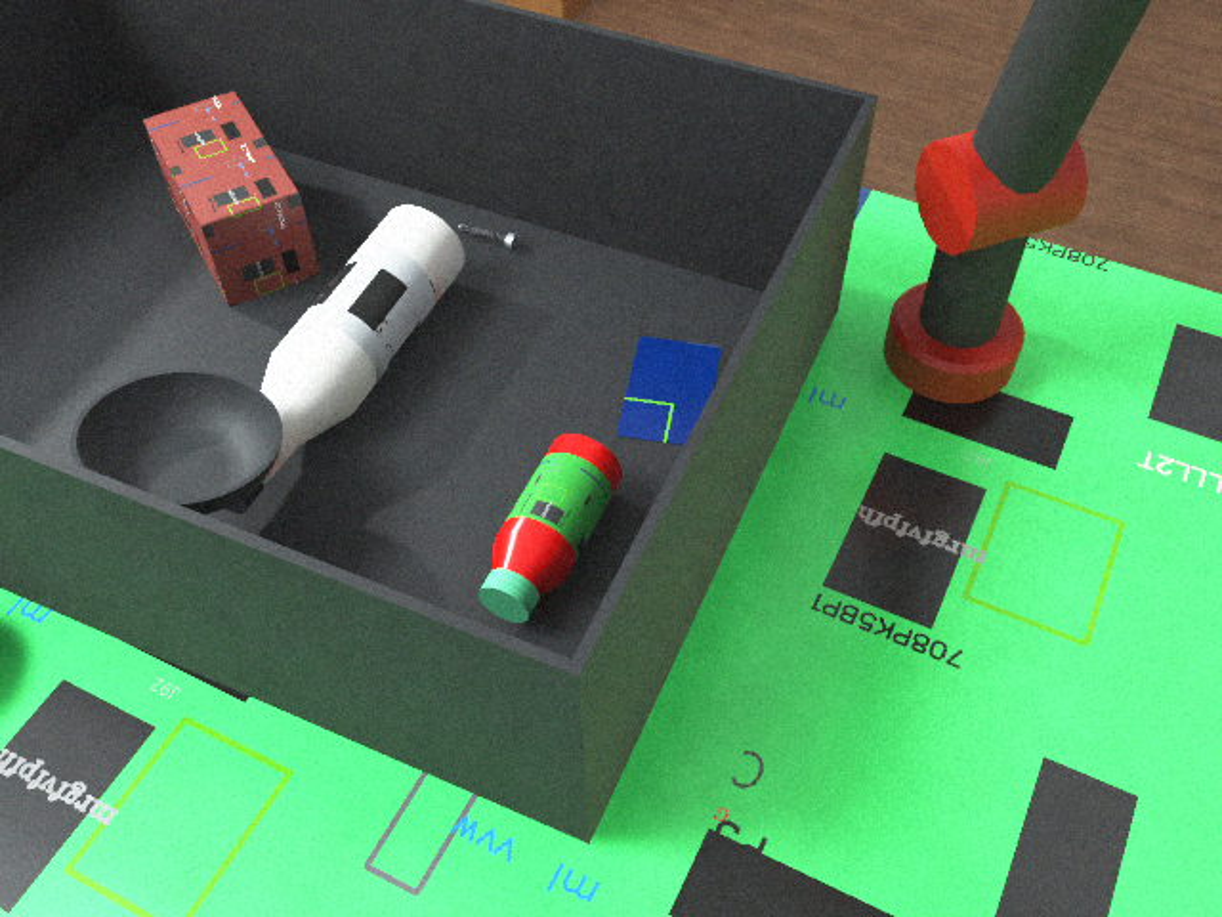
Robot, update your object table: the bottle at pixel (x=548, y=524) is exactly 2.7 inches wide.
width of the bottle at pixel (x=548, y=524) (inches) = 2.7
